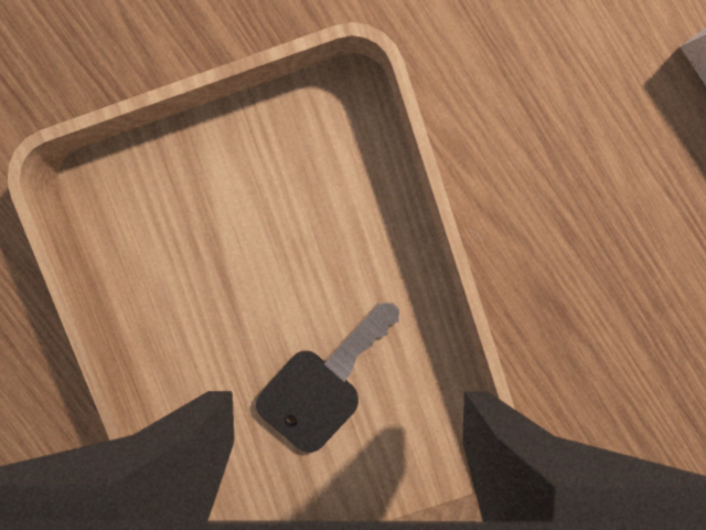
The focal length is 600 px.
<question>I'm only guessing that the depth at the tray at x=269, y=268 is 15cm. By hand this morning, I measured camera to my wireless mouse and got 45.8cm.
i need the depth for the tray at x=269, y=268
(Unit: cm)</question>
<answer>around 18cm</answer>
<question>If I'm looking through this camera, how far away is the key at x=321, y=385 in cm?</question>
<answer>around 18cm</answer>
